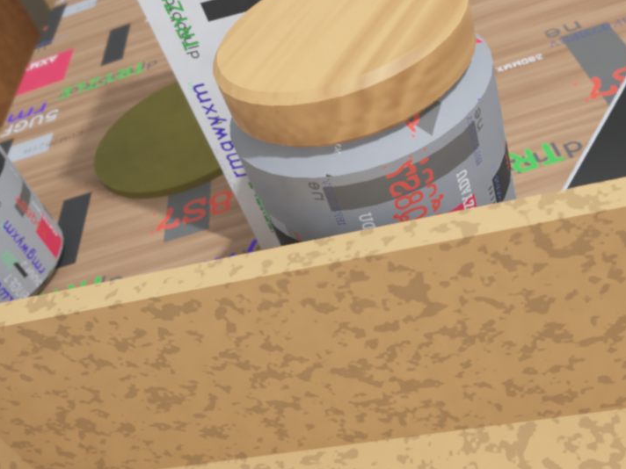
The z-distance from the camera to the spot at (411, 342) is 0.184 metres.
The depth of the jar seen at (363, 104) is 0.159 metres.
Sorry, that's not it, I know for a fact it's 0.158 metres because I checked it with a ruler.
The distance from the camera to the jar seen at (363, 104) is 0.158 metres.
